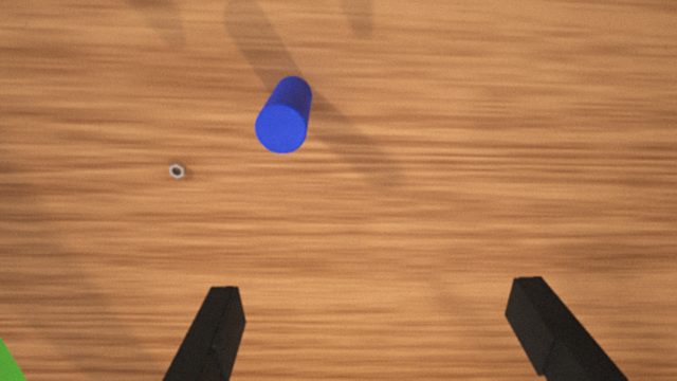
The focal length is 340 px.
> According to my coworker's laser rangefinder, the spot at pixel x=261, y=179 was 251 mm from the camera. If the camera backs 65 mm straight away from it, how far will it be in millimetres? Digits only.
316
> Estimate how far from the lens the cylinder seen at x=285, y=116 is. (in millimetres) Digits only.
157
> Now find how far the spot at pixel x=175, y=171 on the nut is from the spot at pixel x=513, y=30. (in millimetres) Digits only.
240
